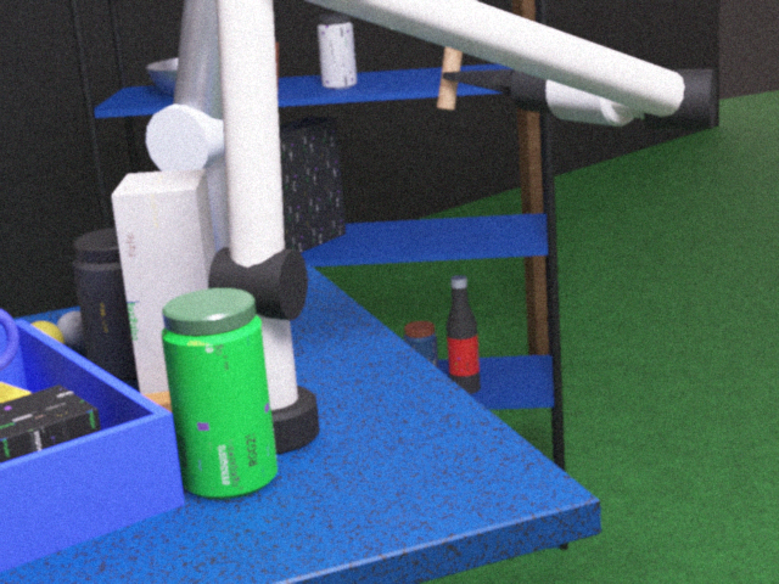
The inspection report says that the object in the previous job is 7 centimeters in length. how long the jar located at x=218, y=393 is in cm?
15.8 centimeters.

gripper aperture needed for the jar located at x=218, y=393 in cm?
7.3 centimeters.

